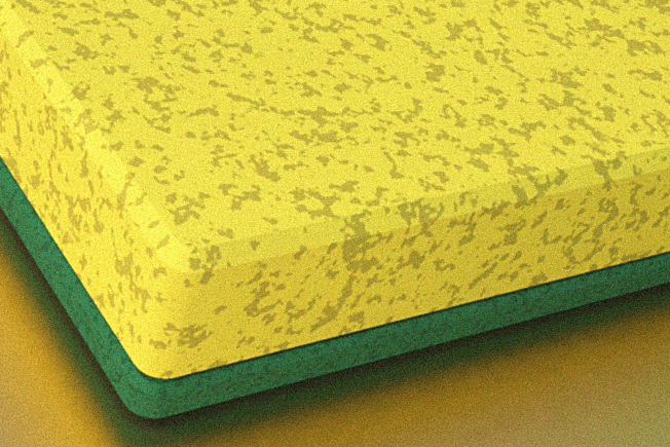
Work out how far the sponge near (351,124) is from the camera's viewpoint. 22.2 cm.
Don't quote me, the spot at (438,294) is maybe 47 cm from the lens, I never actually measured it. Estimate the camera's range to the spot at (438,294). 22.6 cm.
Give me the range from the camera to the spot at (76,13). 22.6 cm.
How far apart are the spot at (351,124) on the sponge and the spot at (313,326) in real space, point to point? 2.7 cm.
